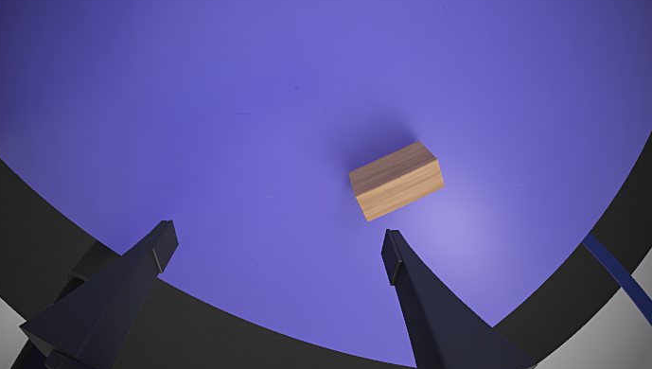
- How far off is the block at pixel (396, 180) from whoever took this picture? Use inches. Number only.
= 9.1
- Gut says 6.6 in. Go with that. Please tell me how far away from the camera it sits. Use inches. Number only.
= 9.1
